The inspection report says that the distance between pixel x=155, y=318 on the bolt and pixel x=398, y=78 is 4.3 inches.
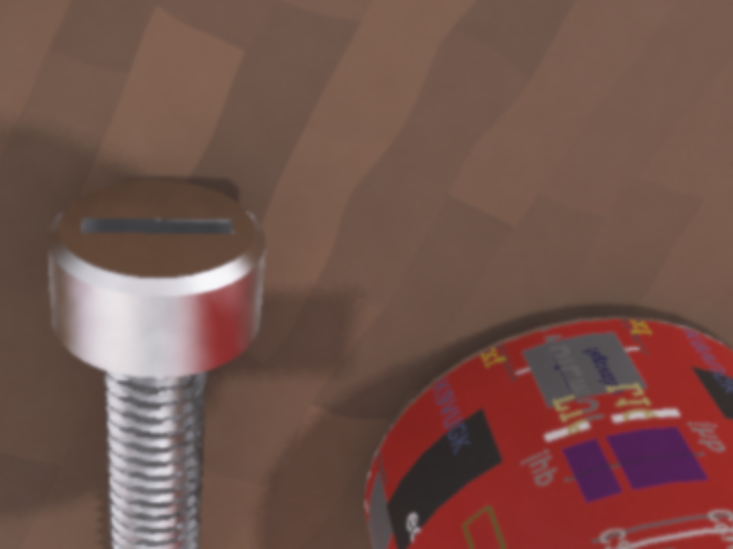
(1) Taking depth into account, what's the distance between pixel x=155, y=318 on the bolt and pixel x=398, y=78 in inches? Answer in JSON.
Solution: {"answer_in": 4.3}
